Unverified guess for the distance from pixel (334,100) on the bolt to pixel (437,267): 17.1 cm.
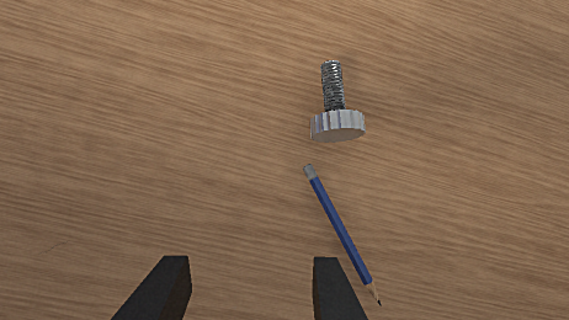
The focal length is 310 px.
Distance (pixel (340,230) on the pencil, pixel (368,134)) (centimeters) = 8
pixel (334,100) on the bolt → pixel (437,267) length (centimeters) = 14.6
